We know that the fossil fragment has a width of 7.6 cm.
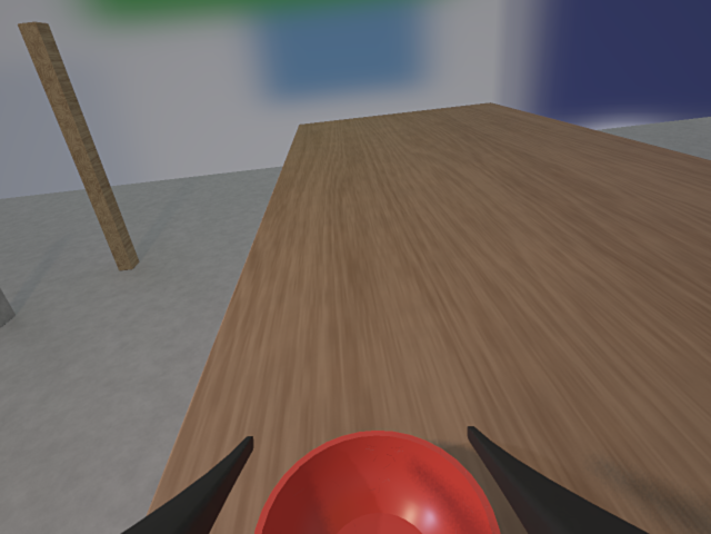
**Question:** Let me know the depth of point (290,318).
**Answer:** 34.3 cm

